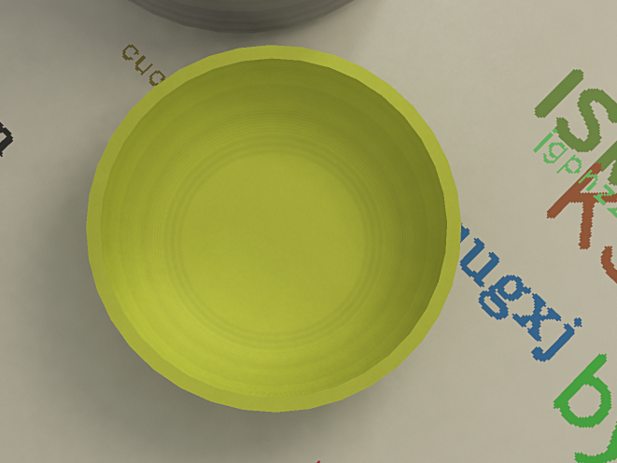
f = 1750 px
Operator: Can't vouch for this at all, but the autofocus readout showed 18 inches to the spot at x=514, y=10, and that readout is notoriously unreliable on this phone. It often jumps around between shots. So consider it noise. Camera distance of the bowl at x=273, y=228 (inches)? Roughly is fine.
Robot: 15 inches.
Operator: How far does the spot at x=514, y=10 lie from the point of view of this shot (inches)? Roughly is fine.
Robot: 16 inches.
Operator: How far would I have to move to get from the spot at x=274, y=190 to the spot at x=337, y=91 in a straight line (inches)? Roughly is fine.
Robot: 1 inch.
